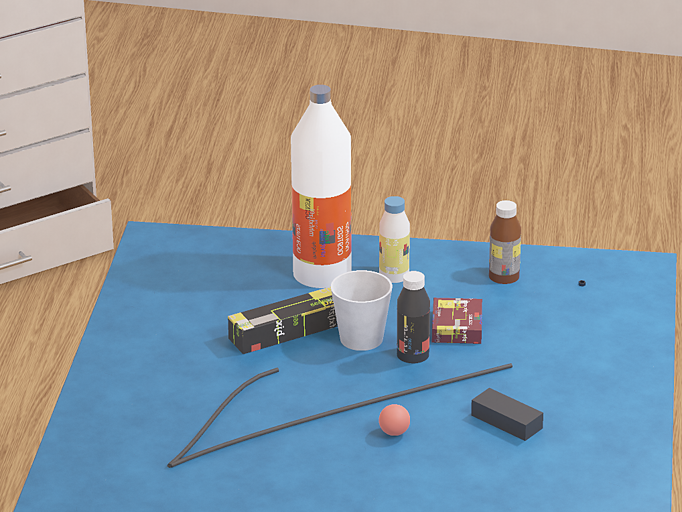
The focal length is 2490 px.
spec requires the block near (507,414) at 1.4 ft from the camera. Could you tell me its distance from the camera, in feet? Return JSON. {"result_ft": 11.2}
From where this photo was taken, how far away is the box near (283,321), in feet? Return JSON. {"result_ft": 11.8}
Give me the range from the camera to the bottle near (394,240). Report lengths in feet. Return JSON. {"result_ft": 12.2}
